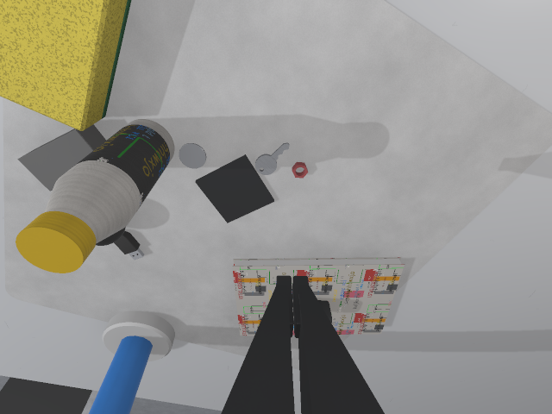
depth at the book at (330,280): 0.341 m
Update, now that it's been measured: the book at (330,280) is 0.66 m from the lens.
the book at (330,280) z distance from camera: 0.66 m
